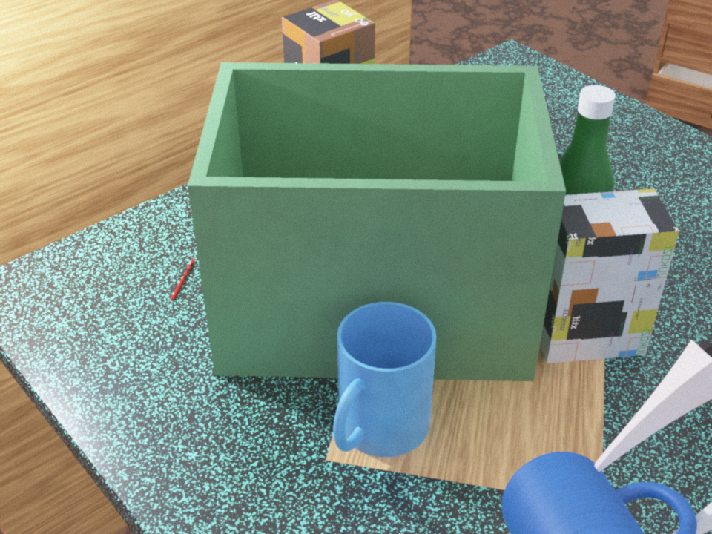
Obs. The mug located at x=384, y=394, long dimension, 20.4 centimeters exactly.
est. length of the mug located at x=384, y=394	20.4 centimeters.
